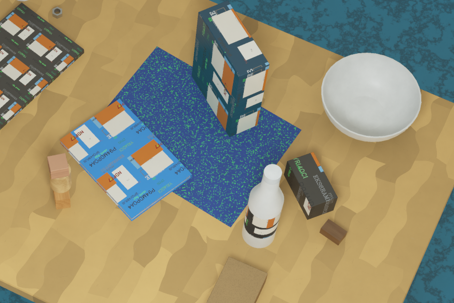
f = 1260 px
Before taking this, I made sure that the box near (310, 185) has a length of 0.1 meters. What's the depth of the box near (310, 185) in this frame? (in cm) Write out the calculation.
Physical size = 10.0 cm (your figure)
Edge pixels: (296, 158), (324, 212)
Size in the image = √((324 - 296)² + (212 - 158)²) = 61 px
Distance from the camera = focal length × physical size / size in the image = 1260 × 10.0 / 61 = 206.6 cm
